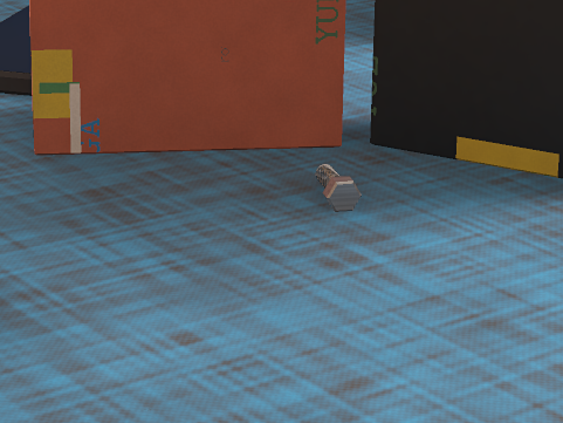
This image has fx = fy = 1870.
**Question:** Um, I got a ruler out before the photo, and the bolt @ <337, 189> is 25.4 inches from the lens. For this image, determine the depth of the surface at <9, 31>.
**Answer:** ~32.9 inches

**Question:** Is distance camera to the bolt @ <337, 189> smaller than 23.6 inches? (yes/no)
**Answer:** no

